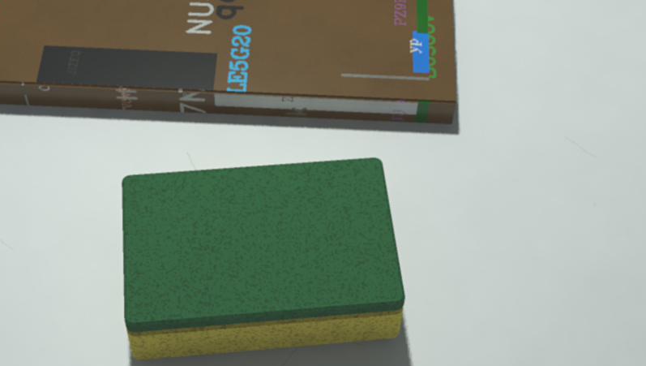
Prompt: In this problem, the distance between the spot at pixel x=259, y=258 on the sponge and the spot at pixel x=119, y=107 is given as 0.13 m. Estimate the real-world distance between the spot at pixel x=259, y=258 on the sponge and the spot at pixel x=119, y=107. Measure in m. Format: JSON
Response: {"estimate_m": 0.13}

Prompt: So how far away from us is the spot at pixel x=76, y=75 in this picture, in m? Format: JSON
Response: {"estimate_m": 0.58}

